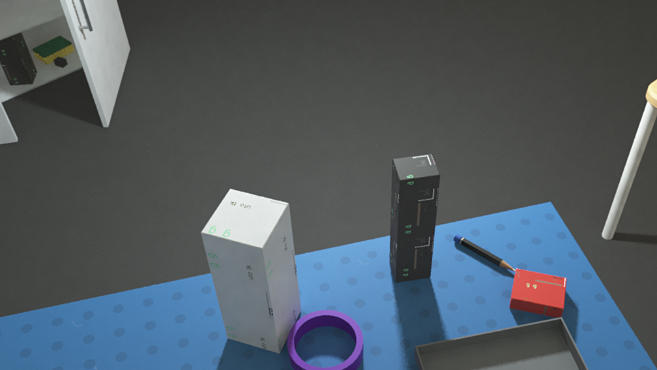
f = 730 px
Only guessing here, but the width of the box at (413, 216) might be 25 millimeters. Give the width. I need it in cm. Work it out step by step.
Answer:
Depth: about 89.5 cm
Opposite edges: (390, 217), (435, 219)
Apparent size = sqrt((435 - 390)^2 + (219 - 217)^2) = 45 px
Physical size = depth * apparent size / focal length = 89.5 * 45 / 730 = 5.5 cm
